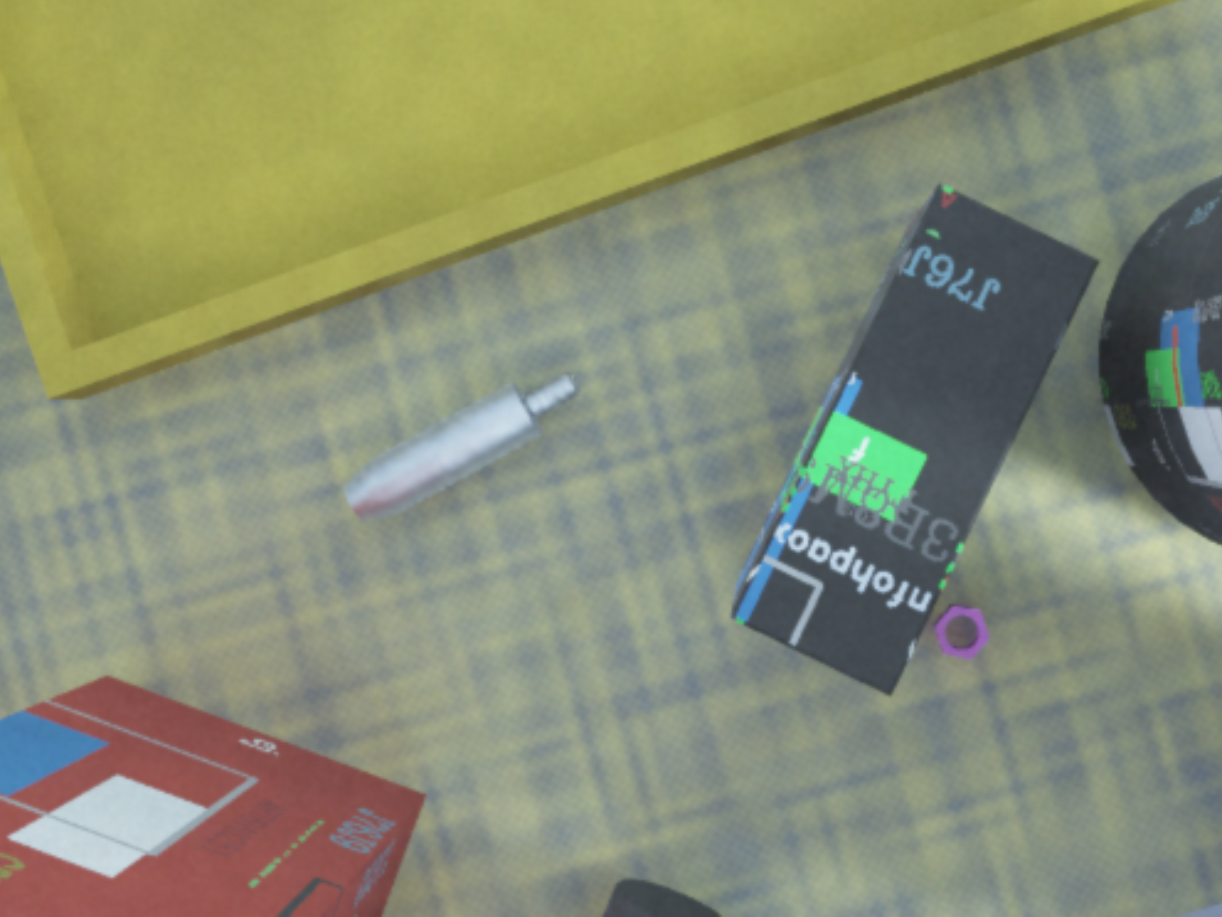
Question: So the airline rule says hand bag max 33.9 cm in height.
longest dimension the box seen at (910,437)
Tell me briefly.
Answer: 7.8 cm, roughly.

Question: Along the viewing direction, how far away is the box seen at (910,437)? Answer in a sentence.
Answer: Its depth is about 31.7 cm.

